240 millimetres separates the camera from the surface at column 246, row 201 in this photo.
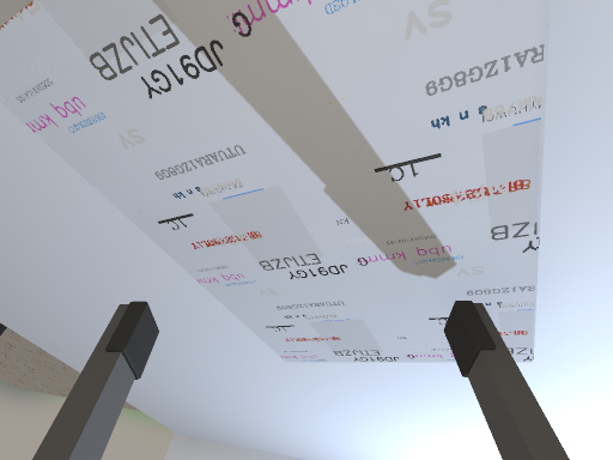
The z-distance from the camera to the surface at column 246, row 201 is 240 millimetres.
